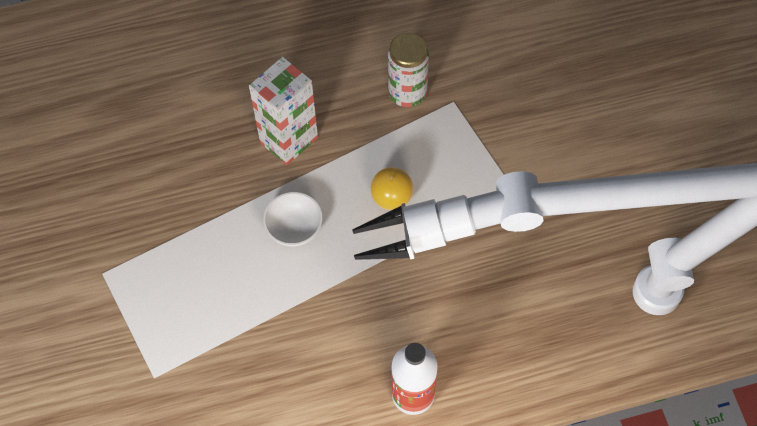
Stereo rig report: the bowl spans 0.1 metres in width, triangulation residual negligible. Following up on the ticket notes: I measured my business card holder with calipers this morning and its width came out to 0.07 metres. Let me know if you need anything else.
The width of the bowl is 0.1 metres.
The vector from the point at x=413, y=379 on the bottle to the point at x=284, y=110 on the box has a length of 0.5 metres.
